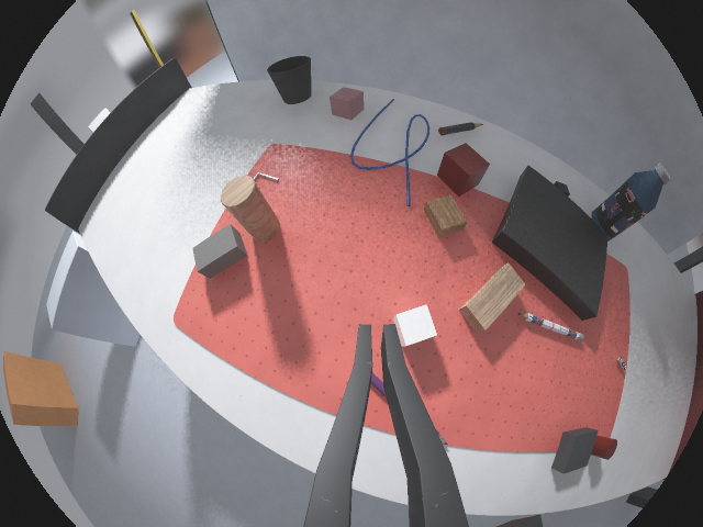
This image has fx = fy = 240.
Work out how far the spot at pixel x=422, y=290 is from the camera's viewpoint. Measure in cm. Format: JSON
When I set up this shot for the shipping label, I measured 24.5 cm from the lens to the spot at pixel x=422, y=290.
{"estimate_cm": 24.5}
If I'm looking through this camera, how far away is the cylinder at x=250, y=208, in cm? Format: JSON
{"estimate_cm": 21.7}
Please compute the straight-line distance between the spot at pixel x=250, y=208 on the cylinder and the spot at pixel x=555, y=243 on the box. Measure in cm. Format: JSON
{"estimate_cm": 35.6}
